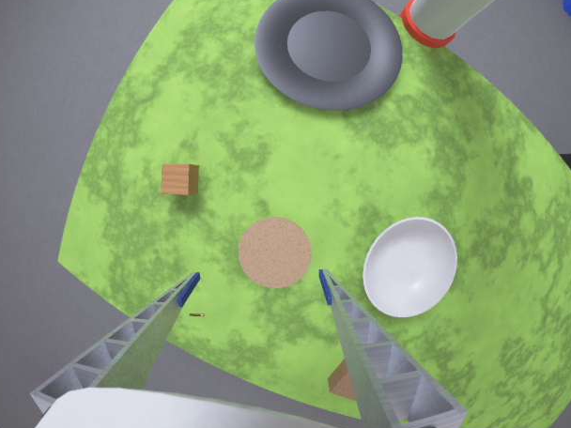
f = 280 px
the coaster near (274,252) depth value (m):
0.371
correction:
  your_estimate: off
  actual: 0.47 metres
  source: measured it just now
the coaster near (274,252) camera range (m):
0.47
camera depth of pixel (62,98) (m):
1.23
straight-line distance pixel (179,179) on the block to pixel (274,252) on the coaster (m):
0.198
